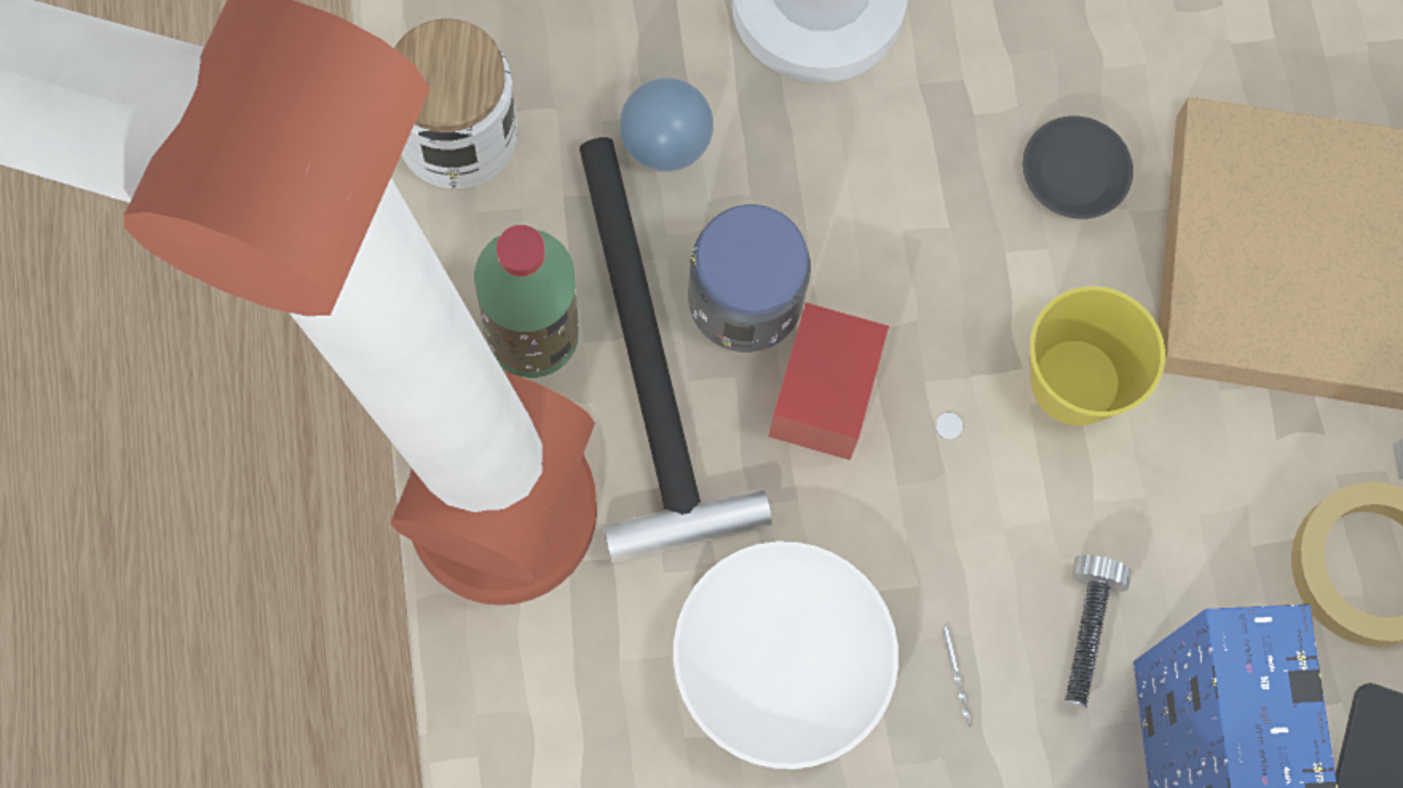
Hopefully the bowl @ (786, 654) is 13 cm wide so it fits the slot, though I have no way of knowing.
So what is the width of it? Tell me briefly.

The bowl @ (786, 654): about 14 cm.

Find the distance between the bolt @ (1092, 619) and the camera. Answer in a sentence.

I'd estimate 147 cm.

